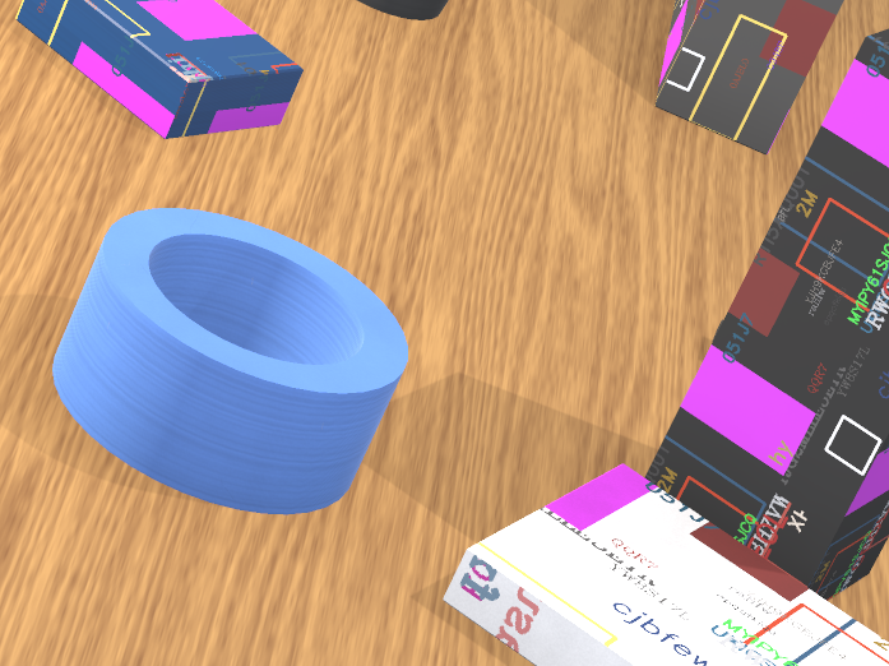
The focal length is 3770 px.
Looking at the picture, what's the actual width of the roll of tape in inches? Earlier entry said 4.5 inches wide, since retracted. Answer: 4.1 inches
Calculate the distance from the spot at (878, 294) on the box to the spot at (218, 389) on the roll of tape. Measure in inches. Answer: 8.8 inches
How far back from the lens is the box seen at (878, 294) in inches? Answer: 48.9 inches
